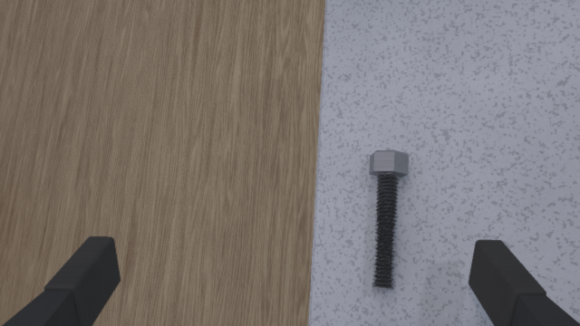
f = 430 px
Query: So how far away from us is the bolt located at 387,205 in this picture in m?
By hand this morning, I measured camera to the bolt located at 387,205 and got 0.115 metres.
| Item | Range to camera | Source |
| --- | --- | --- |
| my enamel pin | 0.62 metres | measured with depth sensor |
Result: 0.115 metres
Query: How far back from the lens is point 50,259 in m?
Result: 1.191 metres
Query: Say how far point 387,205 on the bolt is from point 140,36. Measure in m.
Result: 1.24 metres
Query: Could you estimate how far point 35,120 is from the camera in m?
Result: 1.359 metres
